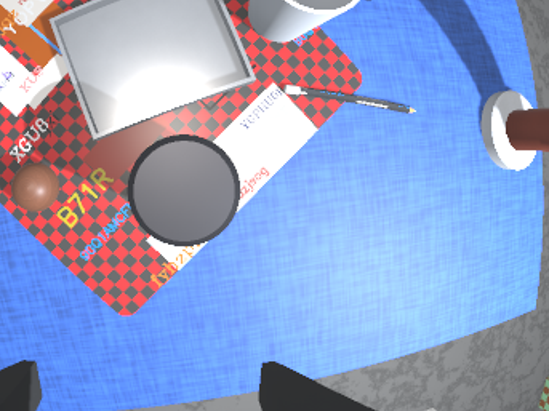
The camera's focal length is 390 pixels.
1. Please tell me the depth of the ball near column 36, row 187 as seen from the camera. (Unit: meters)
0.267
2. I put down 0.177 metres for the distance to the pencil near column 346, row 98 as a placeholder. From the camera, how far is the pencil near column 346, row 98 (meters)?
0.356
